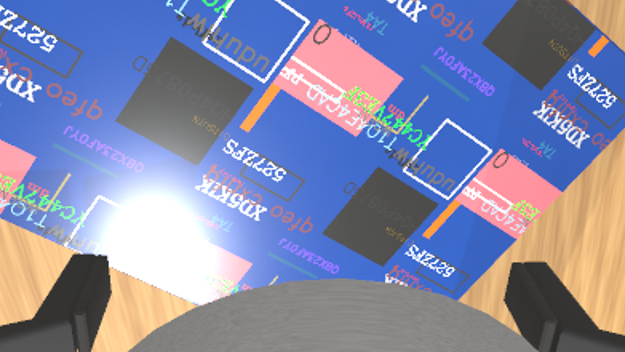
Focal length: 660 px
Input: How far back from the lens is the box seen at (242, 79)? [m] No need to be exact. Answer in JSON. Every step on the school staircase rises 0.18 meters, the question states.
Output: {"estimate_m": 0.21}
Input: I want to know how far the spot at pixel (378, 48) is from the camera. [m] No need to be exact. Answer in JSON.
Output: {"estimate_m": 0.22}
